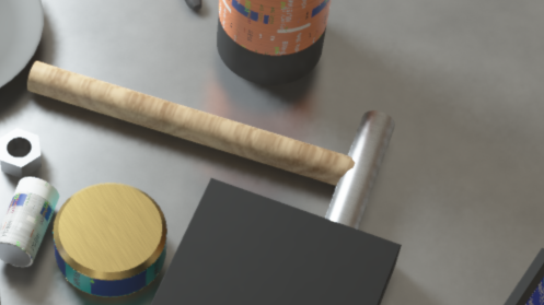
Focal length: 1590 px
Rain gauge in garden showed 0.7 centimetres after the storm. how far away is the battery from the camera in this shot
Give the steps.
True size ≈ 6.7 cm
Endpoints: (8, 262), (42, 180)
Size in pixels = sqrt((42 - 8)^2 + (262 - 180)^2) = 89 px
Depth = focal length * true size / size in pixels = 1590 * 6.7 / 89 = 119.7 cm
